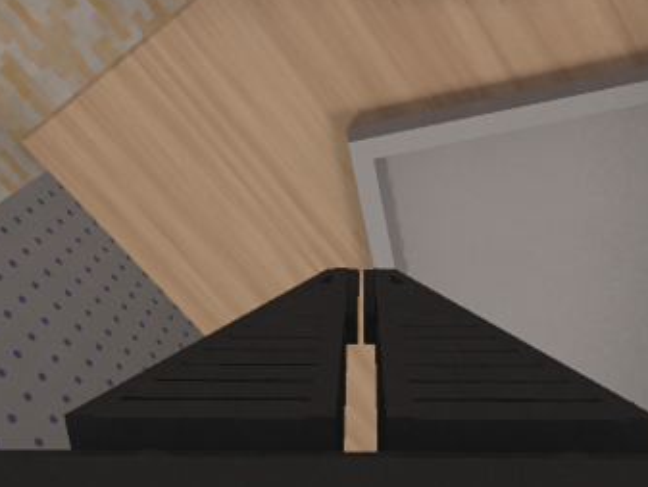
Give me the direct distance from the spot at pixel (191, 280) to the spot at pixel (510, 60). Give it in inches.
approximately 6.1 in
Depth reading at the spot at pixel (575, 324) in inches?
approximately 10.9 in
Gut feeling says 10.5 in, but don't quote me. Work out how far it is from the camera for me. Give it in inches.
approximately 10.9 in
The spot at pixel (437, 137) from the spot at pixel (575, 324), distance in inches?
approximately 4.4 in
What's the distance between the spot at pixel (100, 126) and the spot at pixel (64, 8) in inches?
approximately 37.9 in
